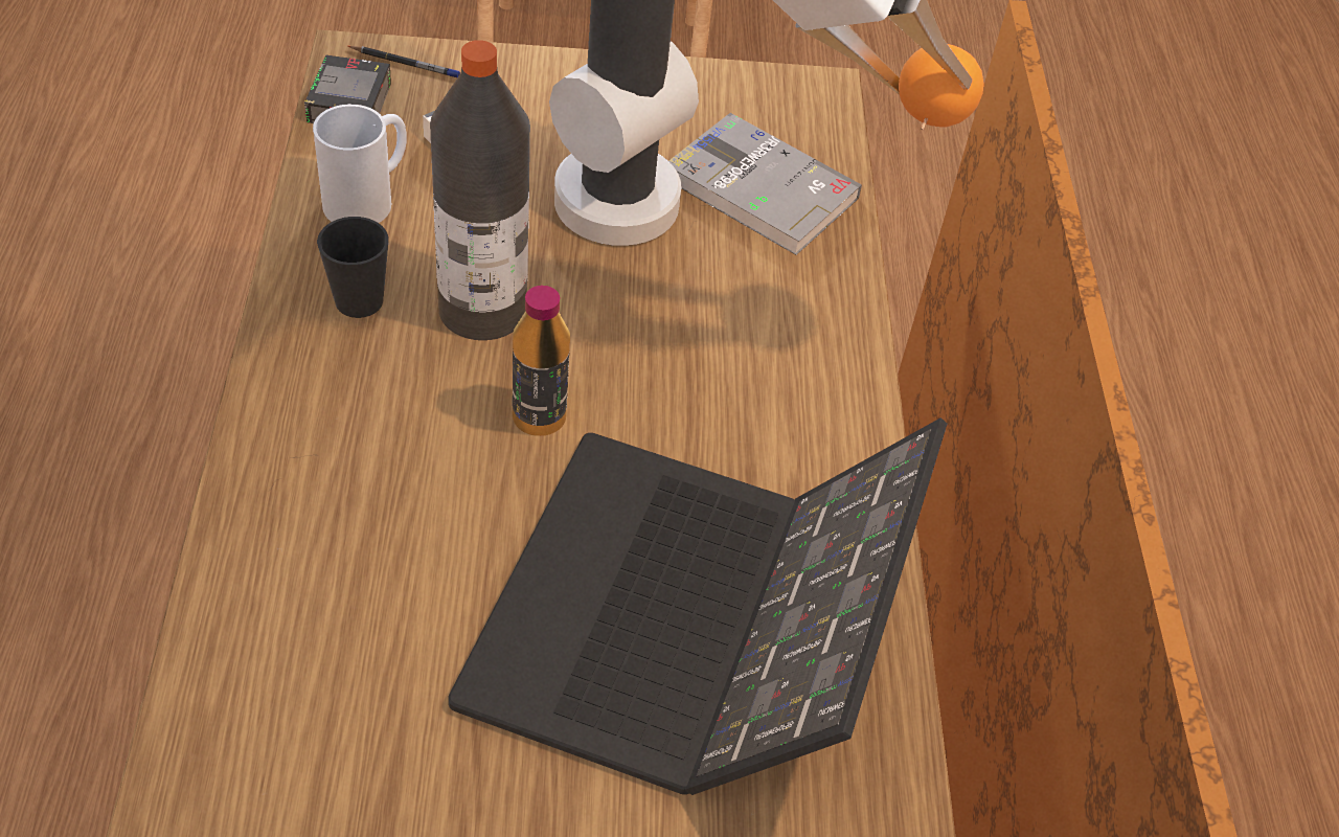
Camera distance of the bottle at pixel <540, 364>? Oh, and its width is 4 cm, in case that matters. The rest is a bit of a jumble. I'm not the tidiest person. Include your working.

True size ≈ 4.0 cm (from the question)
Edges: (513, 360), (568, 360)
Size in the image = 568 - 513 = 55 px
Focal length ≈ 1510 px
Depth = focal length * true size / size in the image = 1510 * 4.0 / 55 = 109.8 cm
